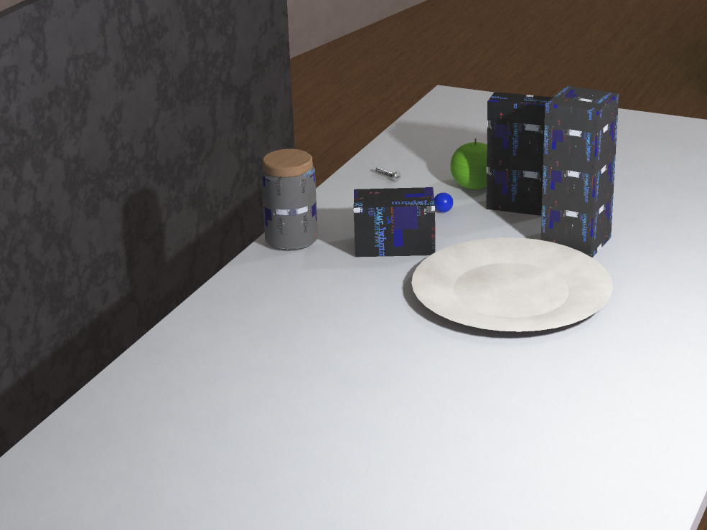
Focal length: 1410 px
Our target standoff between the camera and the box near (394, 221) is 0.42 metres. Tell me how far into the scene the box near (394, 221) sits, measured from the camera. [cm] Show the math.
Physical span ≈ 11.3 cm
Endpoints: (354, 222), (434, 221)
Apparent span = sqrt((434 - 354)^2 + (222 - 221)^2) = 80 px
Depth = focal length * physical span / apparent span = 1410 * 11.3 / 80 = 199.2 cm
